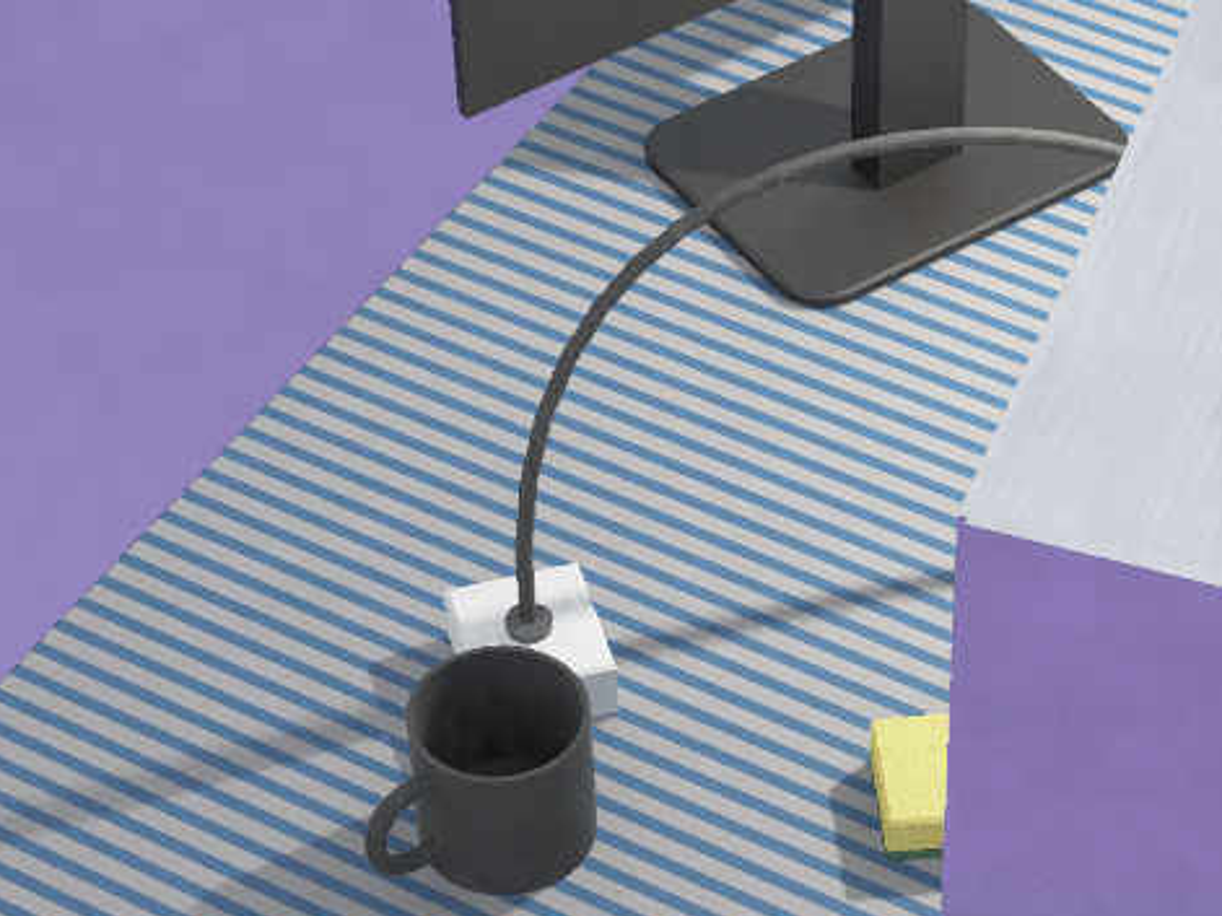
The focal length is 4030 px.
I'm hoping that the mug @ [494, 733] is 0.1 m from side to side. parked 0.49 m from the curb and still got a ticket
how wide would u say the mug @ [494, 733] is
around 0.08 m
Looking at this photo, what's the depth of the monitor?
around 2.16 m
